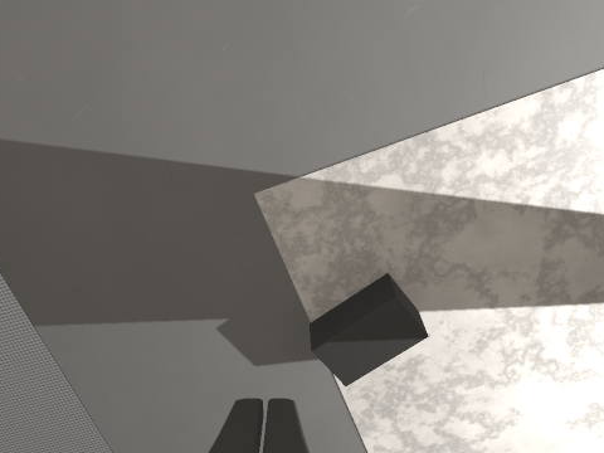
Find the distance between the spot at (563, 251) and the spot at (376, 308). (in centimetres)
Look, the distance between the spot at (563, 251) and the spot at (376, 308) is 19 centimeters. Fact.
19 cm
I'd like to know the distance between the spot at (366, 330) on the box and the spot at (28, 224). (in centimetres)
About 31.3 cm
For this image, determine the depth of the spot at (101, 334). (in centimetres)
About 52.8 cm
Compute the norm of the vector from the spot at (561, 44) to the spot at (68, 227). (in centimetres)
About 44.2 cm
